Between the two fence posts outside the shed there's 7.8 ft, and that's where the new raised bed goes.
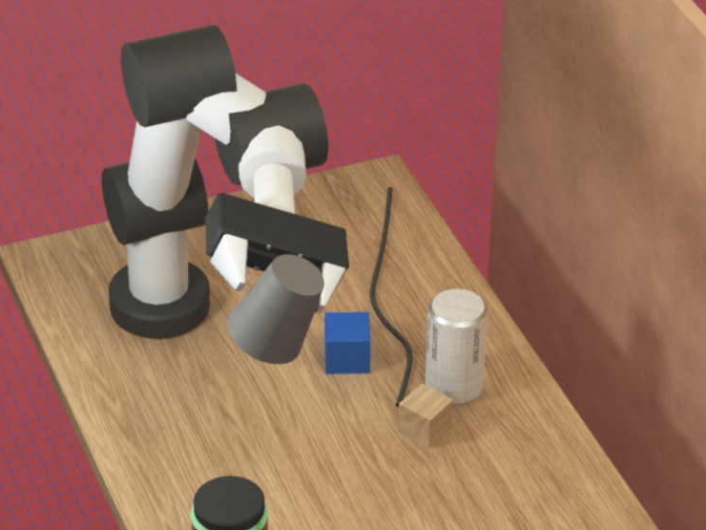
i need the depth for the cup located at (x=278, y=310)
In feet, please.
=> The depth is 7.9 ft.
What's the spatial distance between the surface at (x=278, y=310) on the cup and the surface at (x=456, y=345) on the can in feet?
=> I get 1.3 ft.
